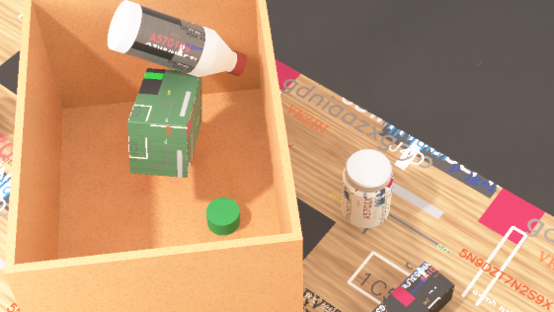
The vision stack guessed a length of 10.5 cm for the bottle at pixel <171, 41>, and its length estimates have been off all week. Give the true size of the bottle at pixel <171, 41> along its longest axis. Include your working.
Depth ≈ 122.5 cm
Edge pixels: (112, 22), (245, 66)
Apparent span = √((245 - 112)² + (66 - 22)²) = 140 px
Focal length ≈ 1000 px
Actual span = depth × apparent span / focal length = 122.5 × 140 / 1000 = 17.1 cm
